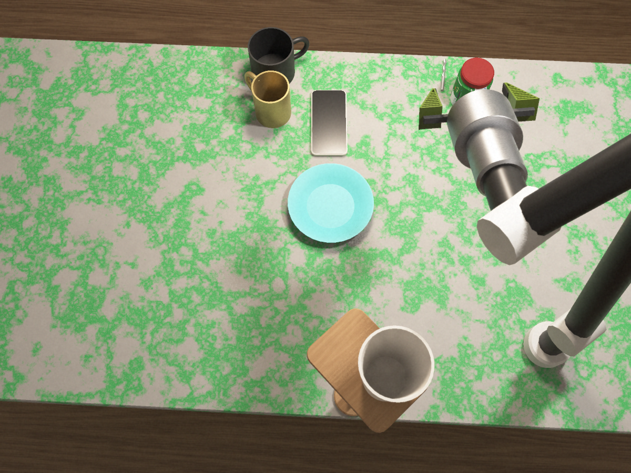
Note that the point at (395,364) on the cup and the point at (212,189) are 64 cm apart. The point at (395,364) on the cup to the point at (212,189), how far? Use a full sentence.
As the crow flies, the point at (395,364) on the cup to the point at (212,189) is 64 cm.
